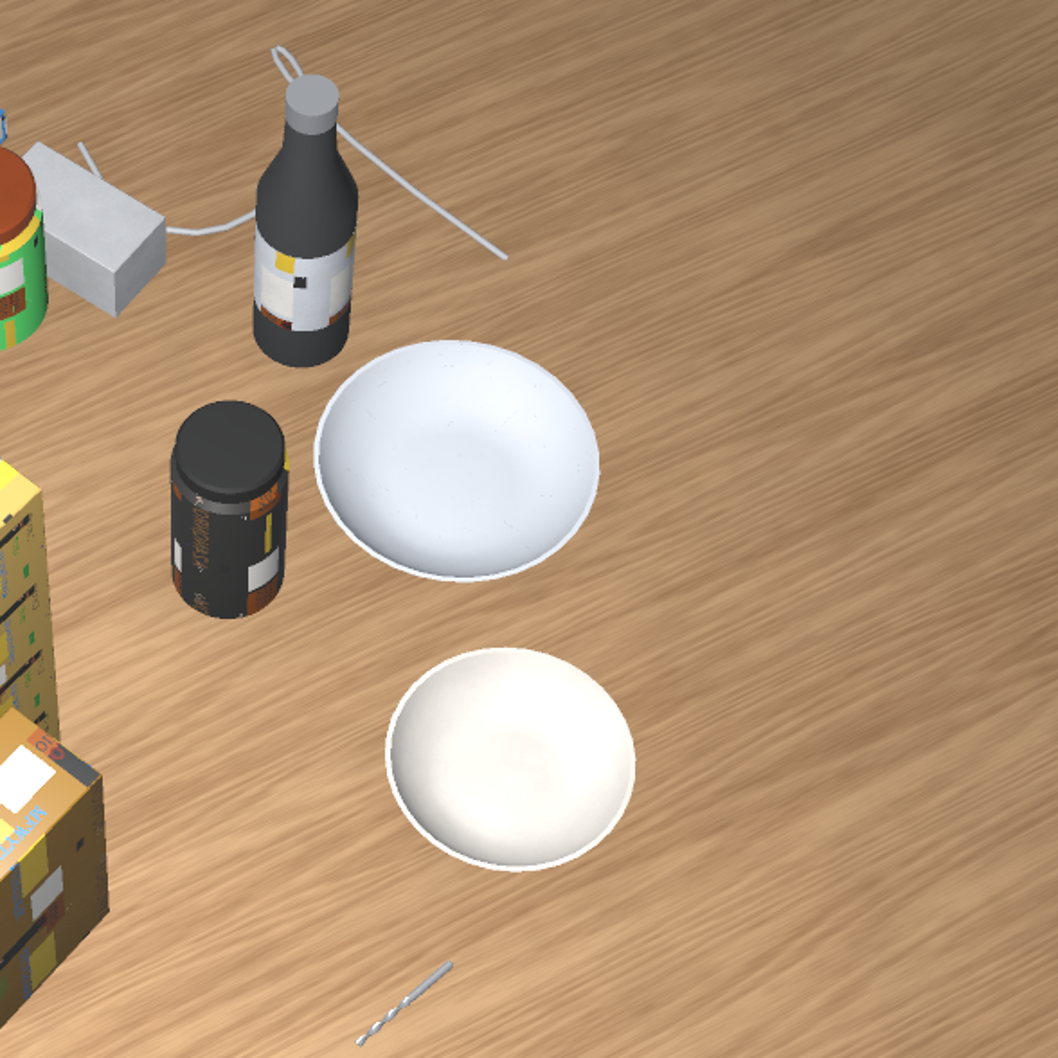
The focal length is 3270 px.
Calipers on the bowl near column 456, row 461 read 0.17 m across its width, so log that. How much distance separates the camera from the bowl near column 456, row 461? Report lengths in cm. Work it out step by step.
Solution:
Actual span ≈ 17.0 cm, as given
Edge pixels: (313, 461), (598, 461)
Apparent span = 598 − 313 = 285 px
Depth = focal length × actual span ÷ apparent span = 3270 × 17.0 ÷ 285 = 195.1 cm
